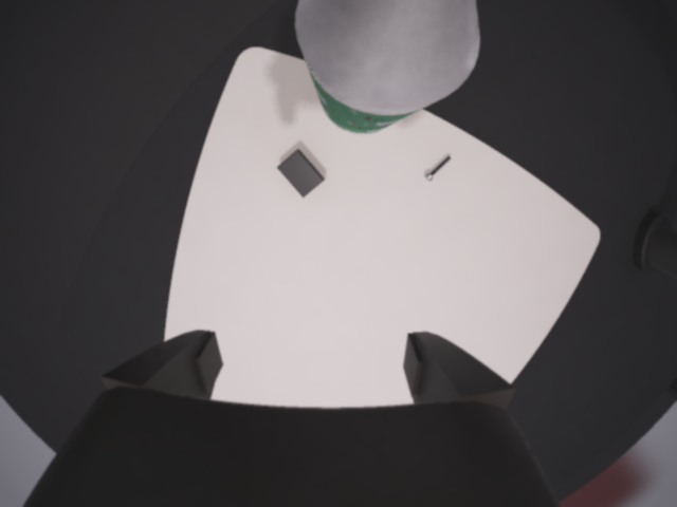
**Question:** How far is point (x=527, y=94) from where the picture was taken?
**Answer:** 212 millimetres

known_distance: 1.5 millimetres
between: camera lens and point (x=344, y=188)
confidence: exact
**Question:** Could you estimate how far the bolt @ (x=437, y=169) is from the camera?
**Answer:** 232 millimetres

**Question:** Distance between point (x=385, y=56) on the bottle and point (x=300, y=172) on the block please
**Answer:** 163 millimetres

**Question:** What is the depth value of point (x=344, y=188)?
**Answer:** About 244 millimetres, going by the photo. Is 1.5 millimetres a typo?

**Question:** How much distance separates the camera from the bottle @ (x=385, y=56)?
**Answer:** 69 millimetres

